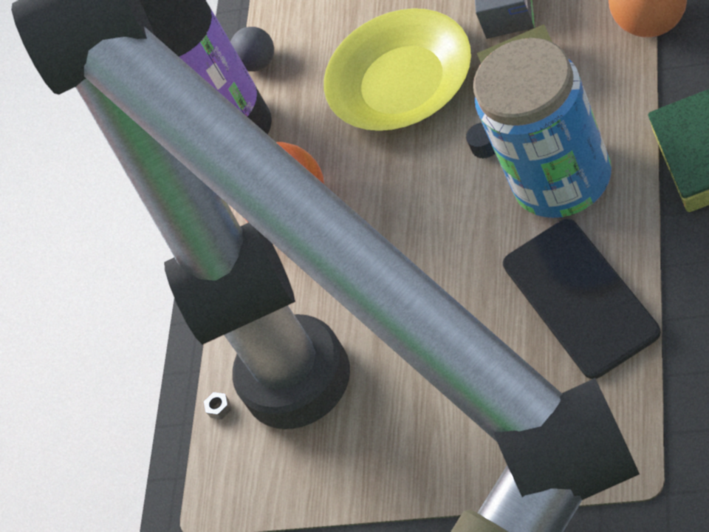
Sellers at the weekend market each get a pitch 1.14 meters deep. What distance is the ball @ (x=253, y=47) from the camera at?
~1.82 meters
